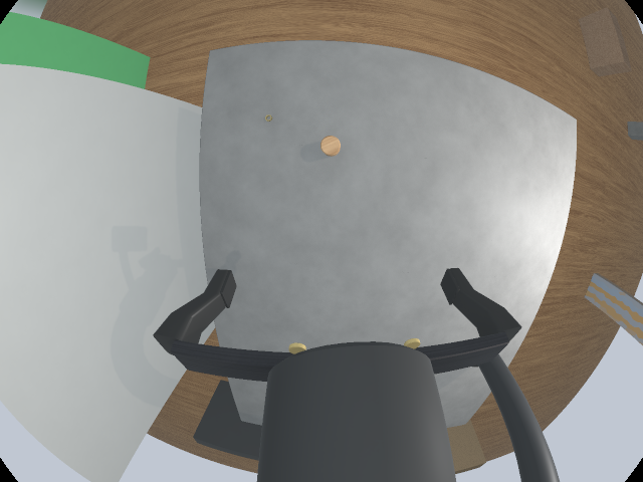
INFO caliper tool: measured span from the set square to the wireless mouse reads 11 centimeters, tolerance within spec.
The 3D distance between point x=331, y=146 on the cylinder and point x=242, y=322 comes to 37 centimeters.
